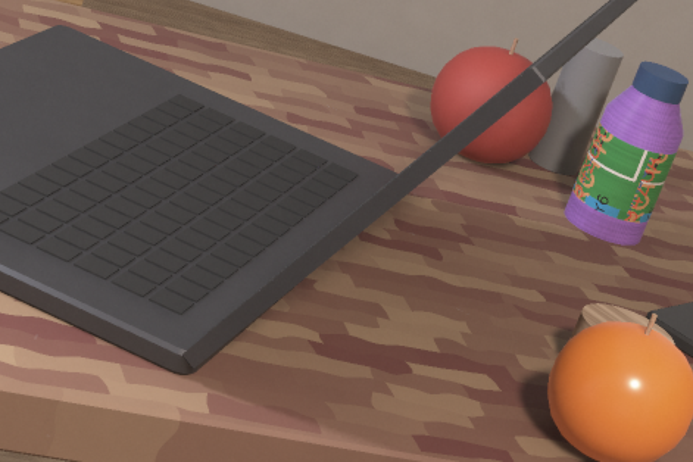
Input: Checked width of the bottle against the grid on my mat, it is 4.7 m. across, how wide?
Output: That 4.7 m doesn't fit this picture. I'd estimate 4.7 centimeters.
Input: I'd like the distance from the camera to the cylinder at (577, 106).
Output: 142.9 centimeters.
